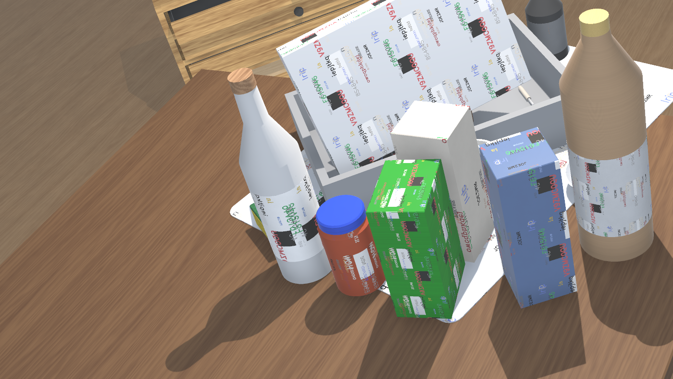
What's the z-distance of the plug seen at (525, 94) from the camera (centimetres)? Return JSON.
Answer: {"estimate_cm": 146}
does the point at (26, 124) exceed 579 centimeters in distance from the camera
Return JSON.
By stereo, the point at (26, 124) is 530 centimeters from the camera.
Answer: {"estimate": false}
